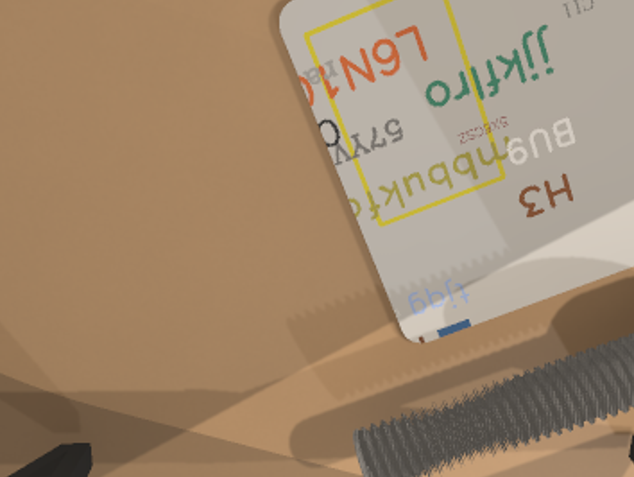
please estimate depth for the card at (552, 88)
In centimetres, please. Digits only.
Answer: 8.3
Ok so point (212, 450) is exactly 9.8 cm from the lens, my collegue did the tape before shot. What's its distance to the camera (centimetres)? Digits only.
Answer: 9.8
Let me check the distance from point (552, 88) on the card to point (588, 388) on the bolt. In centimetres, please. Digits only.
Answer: 4
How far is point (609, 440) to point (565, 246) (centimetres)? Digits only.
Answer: 3.5
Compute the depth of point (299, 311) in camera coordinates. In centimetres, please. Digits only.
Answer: 9
